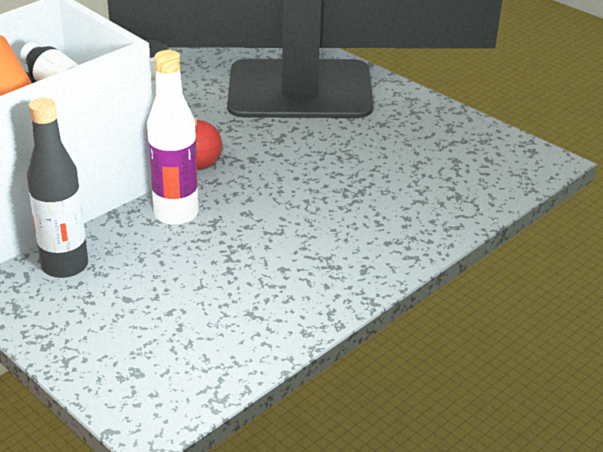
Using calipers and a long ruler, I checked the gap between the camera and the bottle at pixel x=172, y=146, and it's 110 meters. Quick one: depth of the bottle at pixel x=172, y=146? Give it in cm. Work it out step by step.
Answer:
110 meters can't be right, so I'll go by the picture.
Physical size ≈ 5.8 cm
Endpoints: (148, 138), (194, 136)
Size in pixels = √((194 - 148)² + (138 - 136)²) = 46 px
Focal length ≈ 1080 px
Depth = focal length · physical size / size in pixels = 1080 · 5.8 / 46 = 136.2 cm
